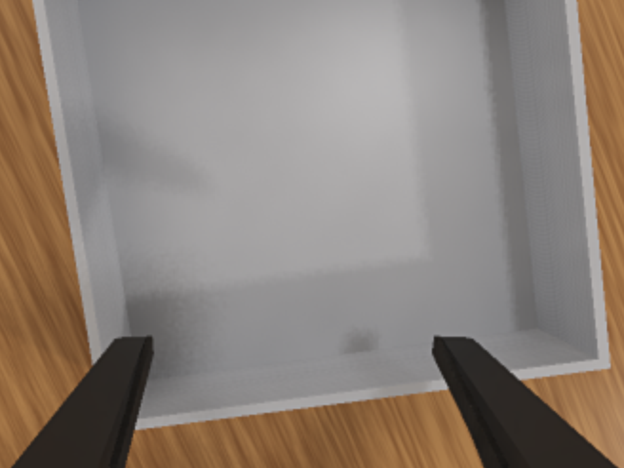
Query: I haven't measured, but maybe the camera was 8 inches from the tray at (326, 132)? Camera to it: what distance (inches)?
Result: 7.8 inches
